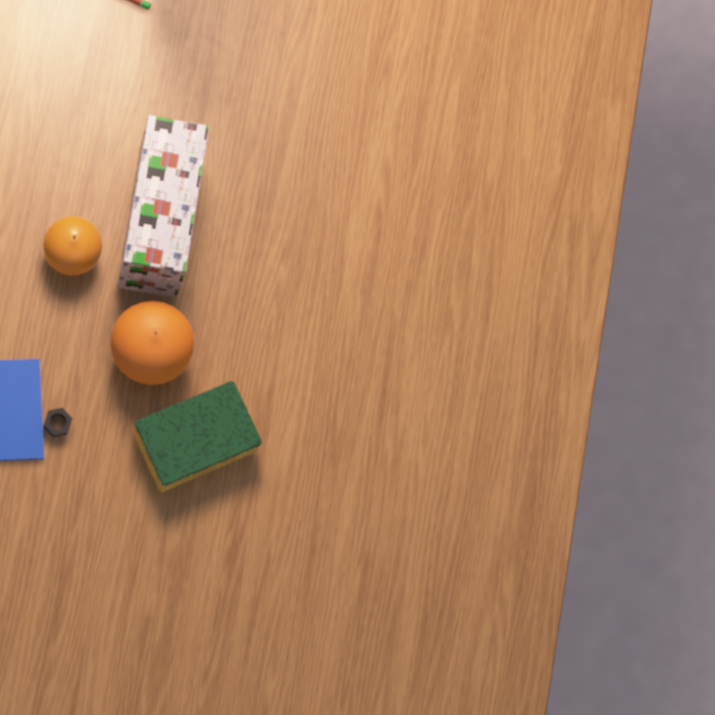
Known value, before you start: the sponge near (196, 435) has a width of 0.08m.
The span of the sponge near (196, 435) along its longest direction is 0.12m.
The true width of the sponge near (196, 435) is 0.08m.
